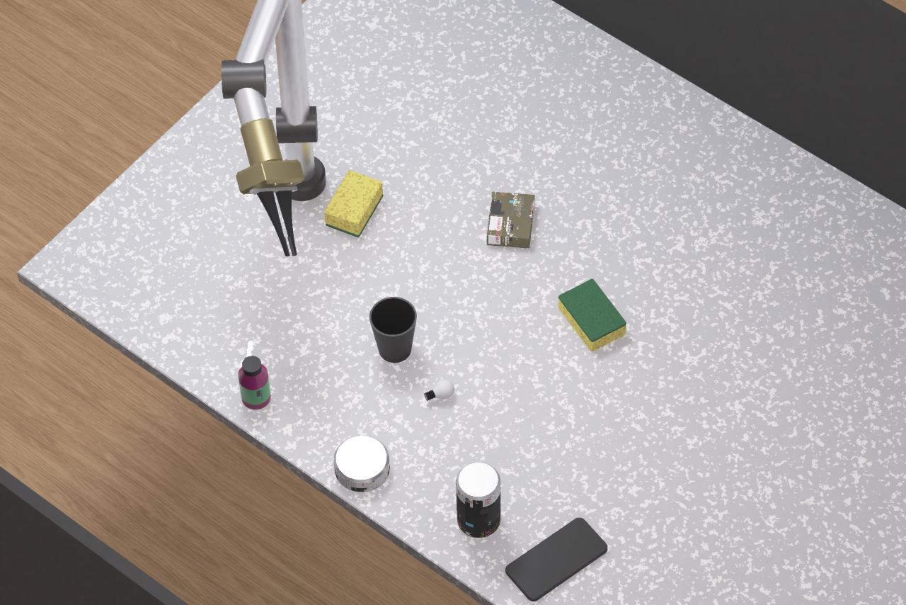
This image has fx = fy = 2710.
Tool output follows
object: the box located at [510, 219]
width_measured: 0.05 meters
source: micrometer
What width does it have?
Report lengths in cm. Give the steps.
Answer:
True span ~ 5.0 cm (as stated)
So the width is 5.0 cm.
